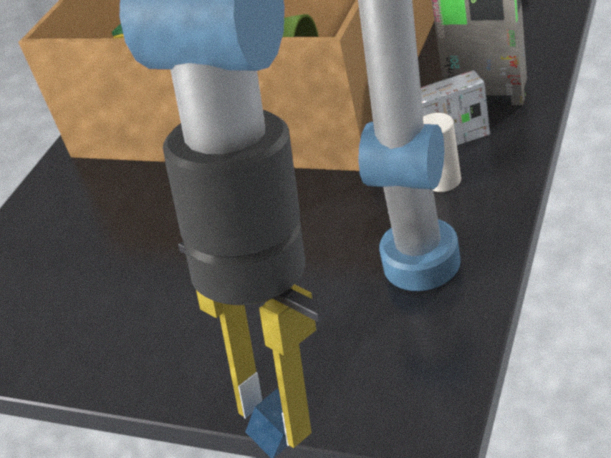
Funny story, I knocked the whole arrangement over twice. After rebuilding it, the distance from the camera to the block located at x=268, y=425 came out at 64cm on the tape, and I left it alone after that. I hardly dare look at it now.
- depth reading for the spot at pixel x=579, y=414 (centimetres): 179
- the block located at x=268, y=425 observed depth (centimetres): 64
